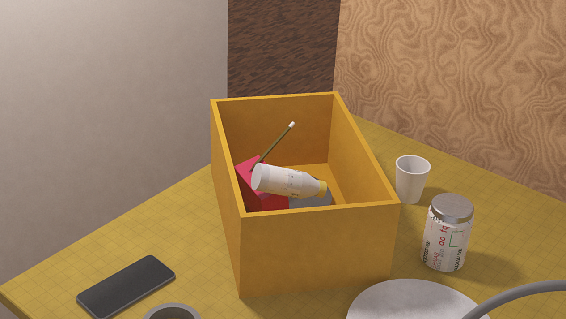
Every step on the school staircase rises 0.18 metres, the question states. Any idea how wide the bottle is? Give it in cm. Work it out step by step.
Depth ≈ 127.1 cm
Edge pixels: (286, 195), (291, 169)
Span in the image = √((291 − 286)² + (195 − 169)²) = 26 px
Focal length ≈ 730 px
Physical span = depth × span in the image / focal length = 127.1 × 26 / 730 = 4.5 cm
